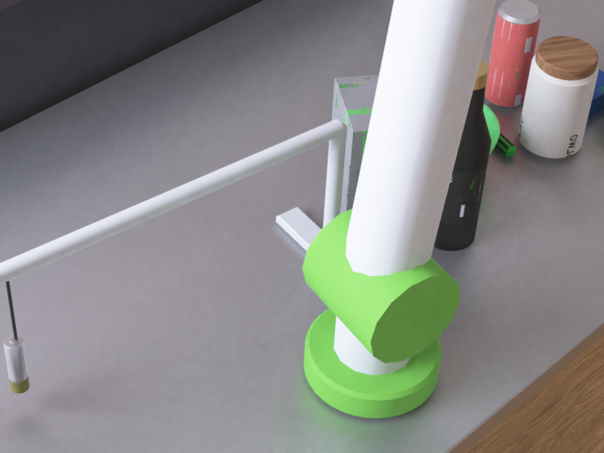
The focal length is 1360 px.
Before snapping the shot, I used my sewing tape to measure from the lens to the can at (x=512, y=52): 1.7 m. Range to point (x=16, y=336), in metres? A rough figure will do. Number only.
1.3
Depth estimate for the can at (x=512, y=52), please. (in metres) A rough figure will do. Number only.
1.7
